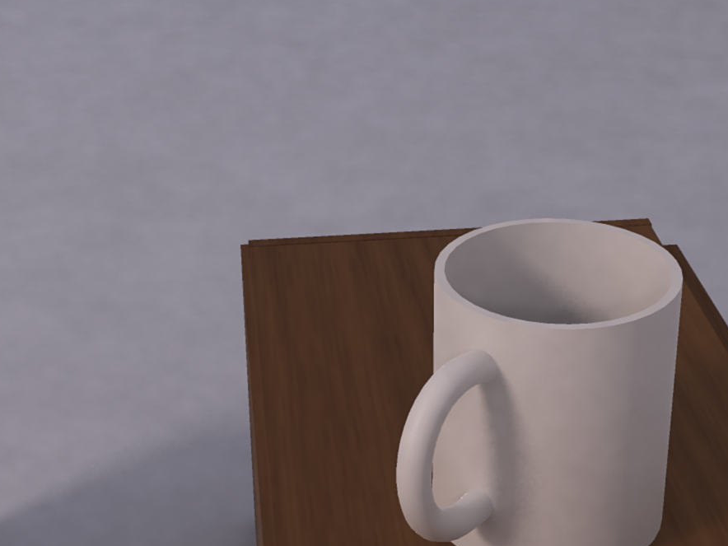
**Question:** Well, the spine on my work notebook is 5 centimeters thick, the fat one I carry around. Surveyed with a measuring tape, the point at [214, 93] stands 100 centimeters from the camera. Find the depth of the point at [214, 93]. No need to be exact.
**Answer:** 100 centimeters

